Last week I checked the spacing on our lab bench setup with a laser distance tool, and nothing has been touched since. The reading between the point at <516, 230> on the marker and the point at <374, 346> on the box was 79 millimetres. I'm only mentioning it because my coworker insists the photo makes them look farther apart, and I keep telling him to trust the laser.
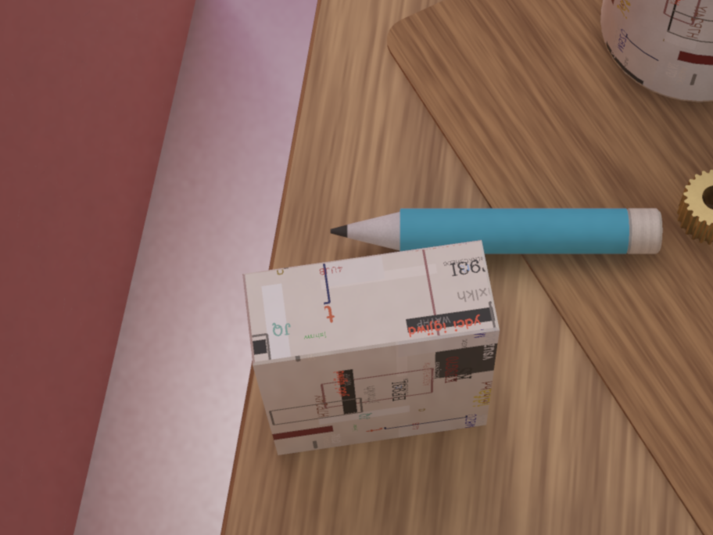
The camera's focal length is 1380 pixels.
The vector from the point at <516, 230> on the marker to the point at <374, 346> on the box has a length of 79 millimetres.
